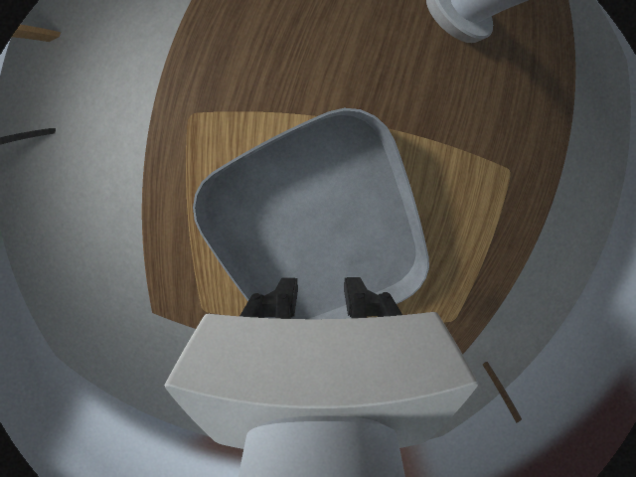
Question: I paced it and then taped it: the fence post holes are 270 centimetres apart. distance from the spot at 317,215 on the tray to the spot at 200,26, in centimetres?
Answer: The distance is about 25.9 centimetres.

